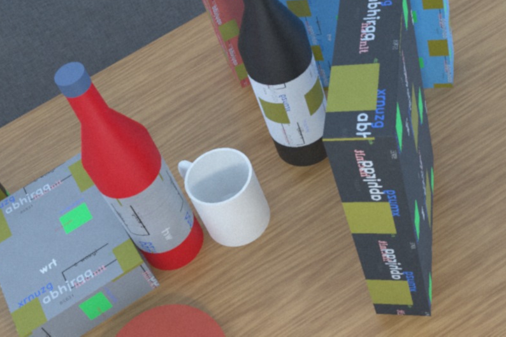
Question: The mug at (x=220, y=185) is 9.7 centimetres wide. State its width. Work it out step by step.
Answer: Actual size ≈ 9.7 cm (from the question)
So the width is 9.7 cm.
